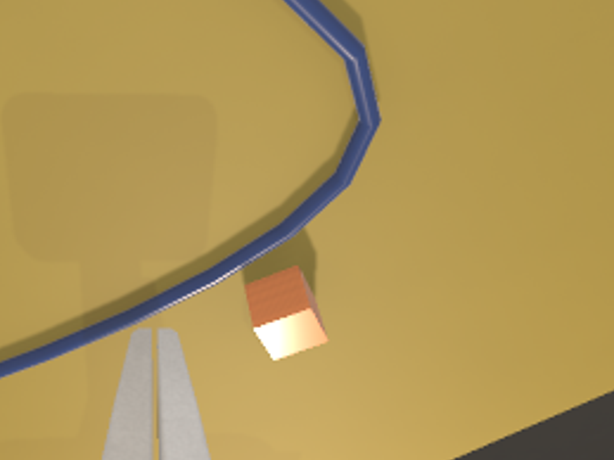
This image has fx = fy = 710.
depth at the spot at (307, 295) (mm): 218
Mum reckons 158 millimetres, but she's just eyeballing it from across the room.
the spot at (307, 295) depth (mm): 218
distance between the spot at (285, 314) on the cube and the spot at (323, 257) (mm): 23
